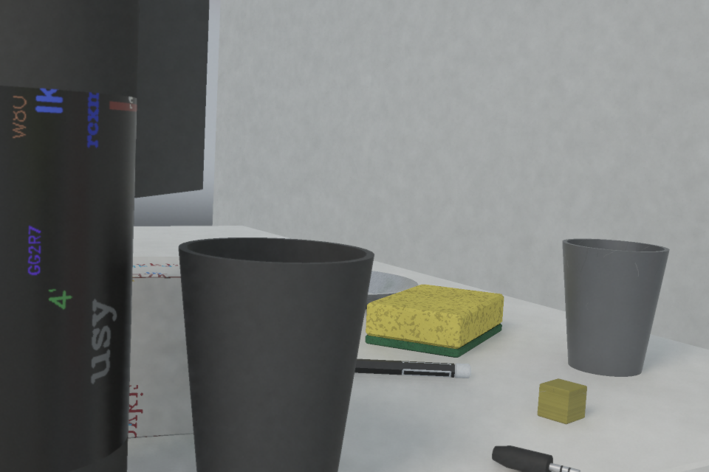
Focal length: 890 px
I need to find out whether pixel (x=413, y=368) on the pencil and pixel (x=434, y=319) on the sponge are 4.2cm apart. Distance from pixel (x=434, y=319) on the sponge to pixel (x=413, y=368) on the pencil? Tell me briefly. Somewhere around 6.7cm.
